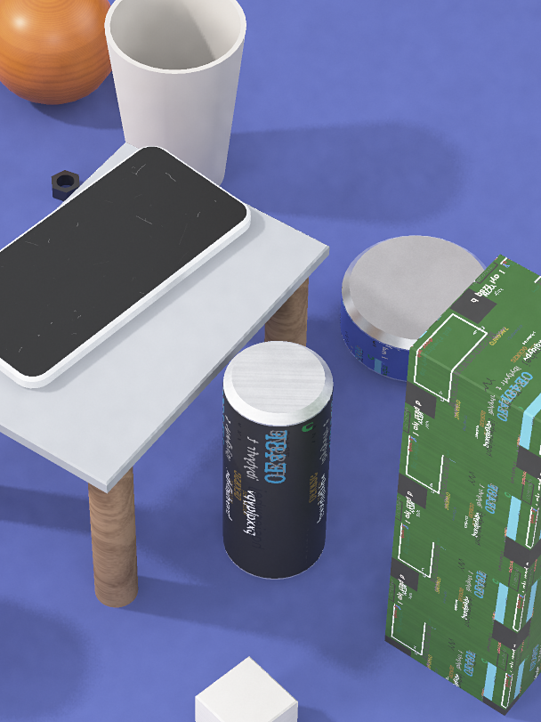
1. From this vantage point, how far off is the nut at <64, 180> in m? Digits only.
1.5
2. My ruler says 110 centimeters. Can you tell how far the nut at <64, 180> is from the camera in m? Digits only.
1.1
